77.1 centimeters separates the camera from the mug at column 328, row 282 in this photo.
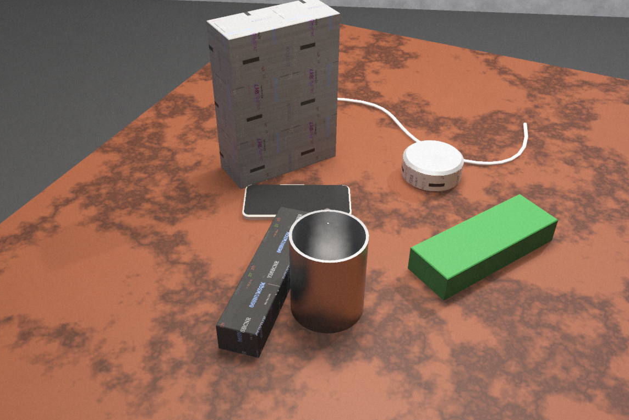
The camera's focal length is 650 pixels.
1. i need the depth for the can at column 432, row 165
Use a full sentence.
The range from the camera to the can at column 432, row 165 is 104.4 centimeters.
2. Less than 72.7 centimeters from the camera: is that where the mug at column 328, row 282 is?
no
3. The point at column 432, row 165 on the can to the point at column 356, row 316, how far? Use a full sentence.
The direct distance between the point at column 432, row 165 on the can and the point at column 356, row 316 works out to 32.3 centimeters.
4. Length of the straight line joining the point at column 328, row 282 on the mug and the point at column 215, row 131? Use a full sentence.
Measured in 3D, the distance from the point at column 328, row 282 on the mug to the point at column 215, row 131 is 52 centimeters.
